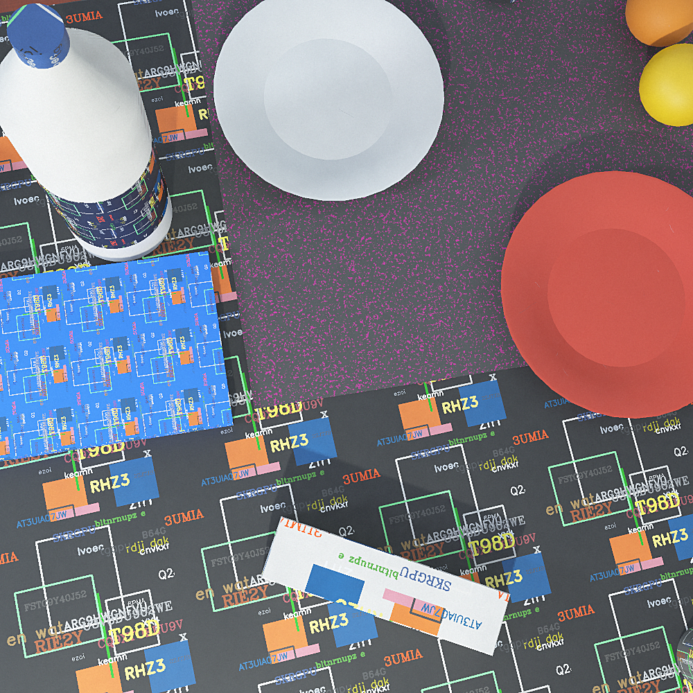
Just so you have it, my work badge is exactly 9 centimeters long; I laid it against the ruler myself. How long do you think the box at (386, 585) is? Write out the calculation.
Distance from the camera ~ 72.9 cm
Opposite edges: (271, 547), (501, 625)
Size in pixels = sqrt((501 - 271)**2 + (625 - 547)**2) = 243 px
Focal length ~ 930 px
Physical size = distance from the camera * size in pixels / focal length = 72.9 * 243 / 930 = 19.0 cm
